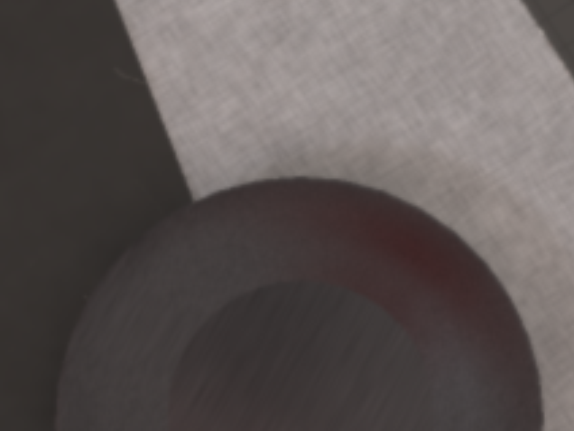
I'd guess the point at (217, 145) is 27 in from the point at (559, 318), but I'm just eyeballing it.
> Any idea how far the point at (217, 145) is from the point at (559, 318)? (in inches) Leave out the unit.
7.2
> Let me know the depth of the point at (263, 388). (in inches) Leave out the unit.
16
